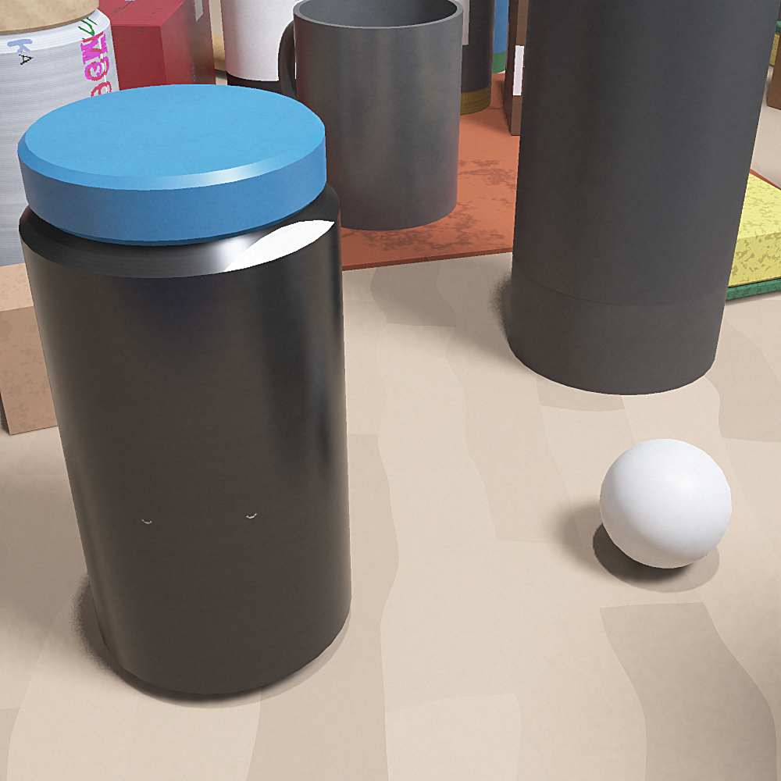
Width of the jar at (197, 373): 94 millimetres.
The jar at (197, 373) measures 94 millimetres across.
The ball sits 416 millimetres from the camera.
